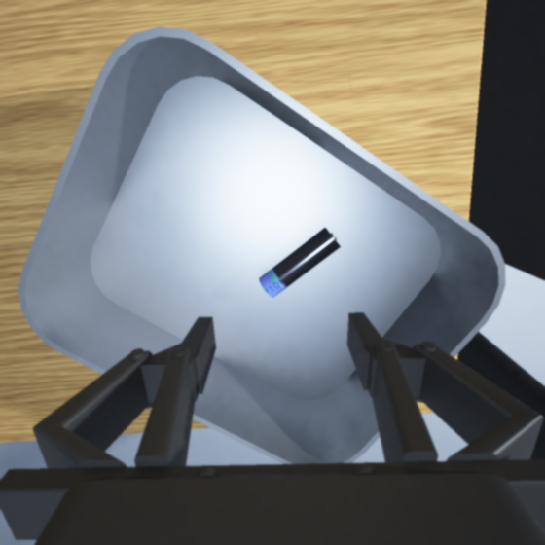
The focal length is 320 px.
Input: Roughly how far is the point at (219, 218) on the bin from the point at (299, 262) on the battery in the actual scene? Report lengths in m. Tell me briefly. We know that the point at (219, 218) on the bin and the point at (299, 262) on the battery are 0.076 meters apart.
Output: 0.076 meters
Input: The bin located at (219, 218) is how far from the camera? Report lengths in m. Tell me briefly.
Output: The depth is 0.27 meters.
